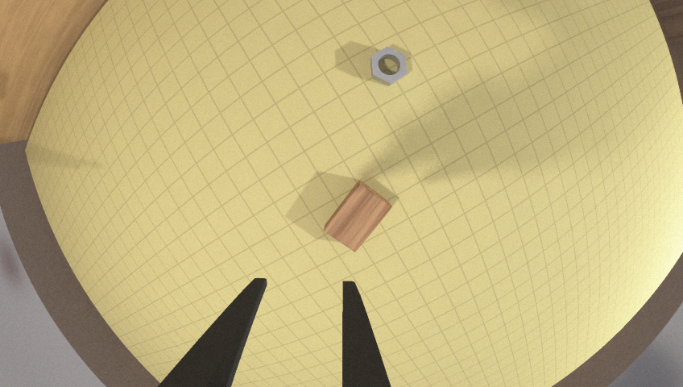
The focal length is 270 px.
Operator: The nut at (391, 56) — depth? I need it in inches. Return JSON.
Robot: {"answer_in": 8.9}
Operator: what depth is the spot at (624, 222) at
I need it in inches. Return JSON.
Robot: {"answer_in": 10.2}
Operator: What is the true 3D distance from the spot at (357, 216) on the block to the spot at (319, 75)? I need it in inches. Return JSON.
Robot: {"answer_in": 5.6}
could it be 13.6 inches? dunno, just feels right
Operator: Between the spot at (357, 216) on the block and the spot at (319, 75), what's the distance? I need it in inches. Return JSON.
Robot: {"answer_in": 5.6}
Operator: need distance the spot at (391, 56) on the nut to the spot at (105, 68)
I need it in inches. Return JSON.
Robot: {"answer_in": 15.3}
